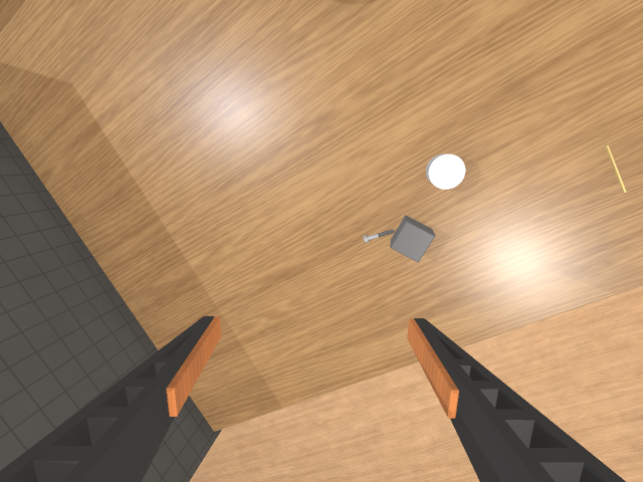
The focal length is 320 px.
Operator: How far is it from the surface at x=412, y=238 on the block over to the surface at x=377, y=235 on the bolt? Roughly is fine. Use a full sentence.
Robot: Going straight from the surface at x=412, y=238 on the block to the surface at x=377, y=235 on the bolt covers 5 cm.
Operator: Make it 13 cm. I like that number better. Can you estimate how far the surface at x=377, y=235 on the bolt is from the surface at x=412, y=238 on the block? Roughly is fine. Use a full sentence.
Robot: The surface at x=412, y=238 on the block and the surface at x=377, y=235 on the bolt are 5 cm apart.
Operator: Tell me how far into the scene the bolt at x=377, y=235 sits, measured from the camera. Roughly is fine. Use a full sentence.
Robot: The range from the camera to the bolt at x=377, y=235 is 41 cm.
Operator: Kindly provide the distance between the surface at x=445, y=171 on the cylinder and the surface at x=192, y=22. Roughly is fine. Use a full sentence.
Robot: Measured point to point, the surface at x=445, y=171 on the cylinder and the surface at x=192, y=22 are 36 cm apart.
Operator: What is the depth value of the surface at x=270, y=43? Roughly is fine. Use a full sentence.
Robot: The distance between the lens and the surface at x=270, y=43 is 39 cm.
